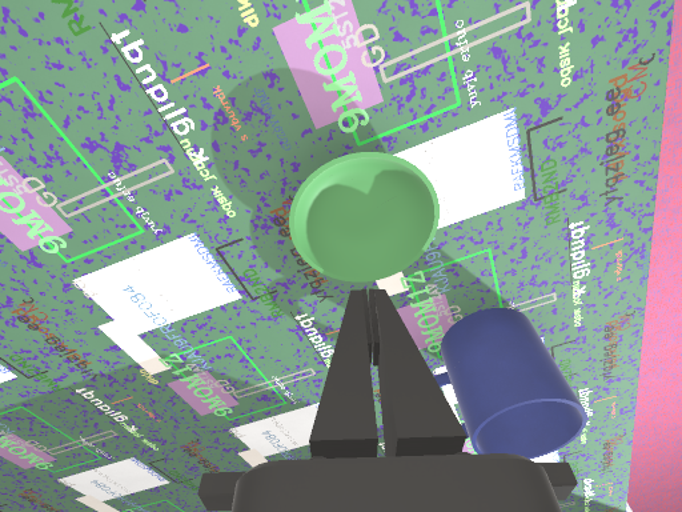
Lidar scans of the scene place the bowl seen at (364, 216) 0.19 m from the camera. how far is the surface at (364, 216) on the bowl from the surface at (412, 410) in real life around 0.121 m
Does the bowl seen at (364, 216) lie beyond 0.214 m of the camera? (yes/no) no
